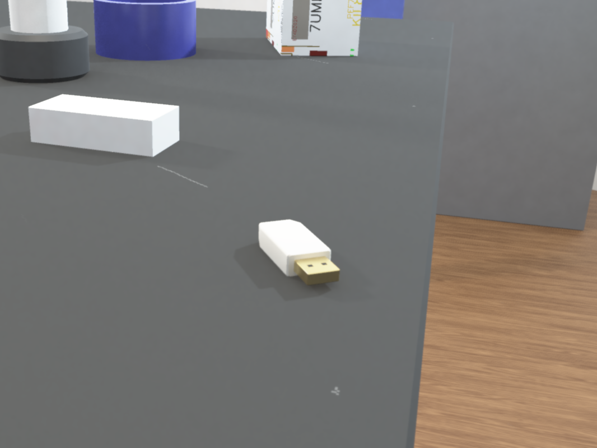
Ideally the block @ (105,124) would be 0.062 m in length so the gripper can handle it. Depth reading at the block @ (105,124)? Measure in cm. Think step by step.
Physical span: about 8.1 cm
Endpoints: (29, 117), (178, 132)
Apparent span = sqrt((178 - 29)^2 + (132 - 117)^2) = 150 px
Focal length: about 760 px
Depth = focal length * physical span / apparent span = 760 * 8.1 / 150 = 41.0 cm
